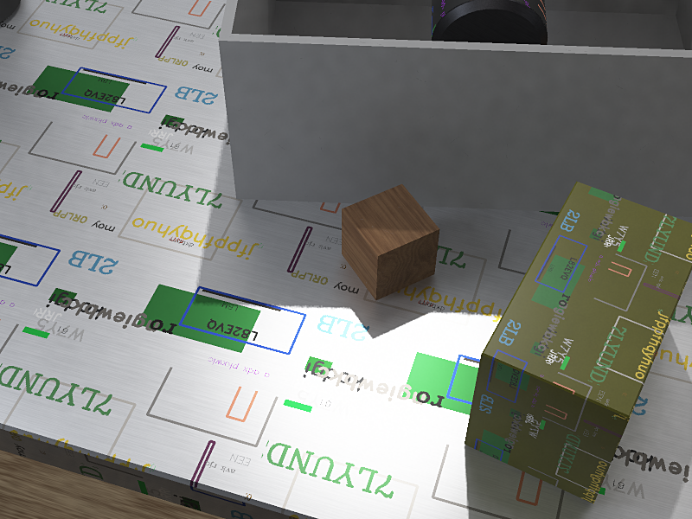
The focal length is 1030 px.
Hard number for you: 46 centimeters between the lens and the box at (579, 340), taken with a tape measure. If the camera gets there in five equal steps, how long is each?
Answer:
9.2 centimeters.
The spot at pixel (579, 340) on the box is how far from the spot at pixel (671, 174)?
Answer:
Around 17.6 centimeters.
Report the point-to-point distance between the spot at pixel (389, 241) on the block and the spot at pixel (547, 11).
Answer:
Around 28 centimeters.
